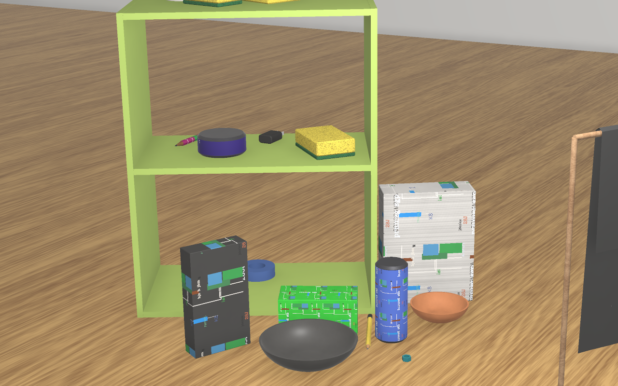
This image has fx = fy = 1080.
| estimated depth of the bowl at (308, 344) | 5.7 feet. |
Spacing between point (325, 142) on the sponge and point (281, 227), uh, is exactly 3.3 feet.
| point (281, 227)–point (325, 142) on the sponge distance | 3.3 feet. |
